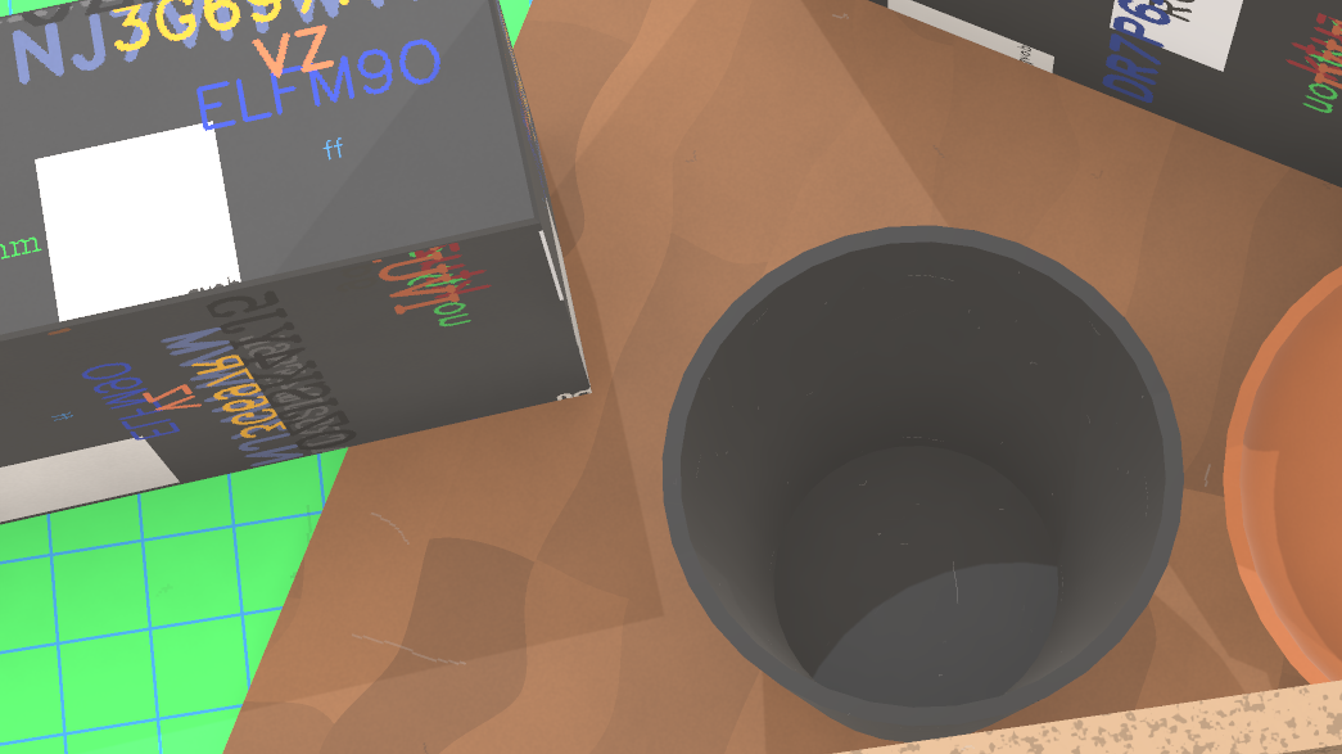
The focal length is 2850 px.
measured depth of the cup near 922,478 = 0.54 meters.
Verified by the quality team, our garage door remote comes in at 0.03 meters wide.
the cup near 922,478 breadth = 0.08 meters.
